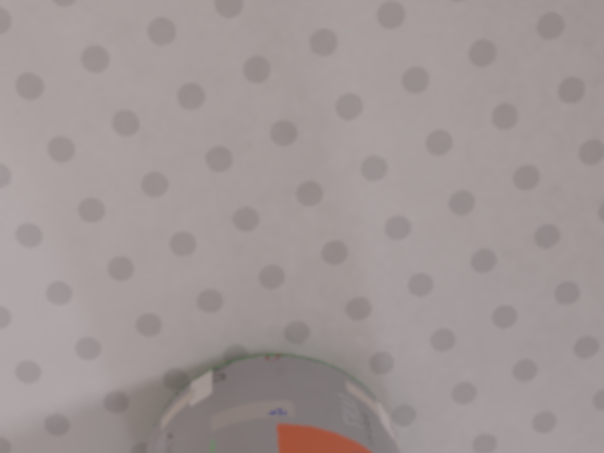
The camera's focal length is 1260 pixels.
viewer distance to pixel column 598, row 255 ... 12.4 in.
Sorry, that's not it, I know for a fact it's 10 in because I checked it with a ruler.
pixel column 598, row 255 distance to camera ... 10 in.
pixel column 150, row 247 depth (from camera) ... 9.8 in.
